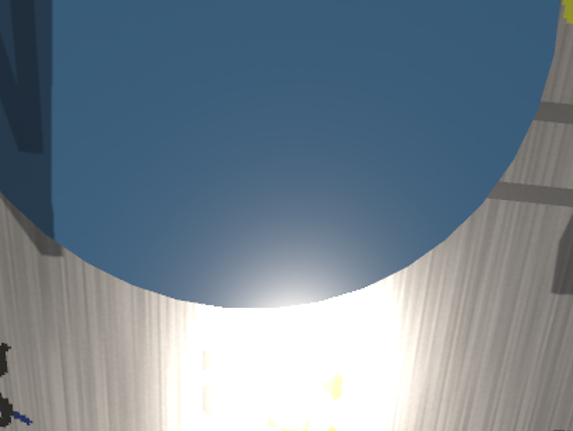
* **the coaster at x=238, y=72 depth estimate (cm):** 10.9
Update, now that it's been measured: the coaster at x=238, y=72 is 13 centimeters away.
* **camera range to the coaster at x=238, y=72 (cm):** 13
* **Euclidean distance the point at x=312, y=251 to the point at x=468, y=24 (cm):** 5.5
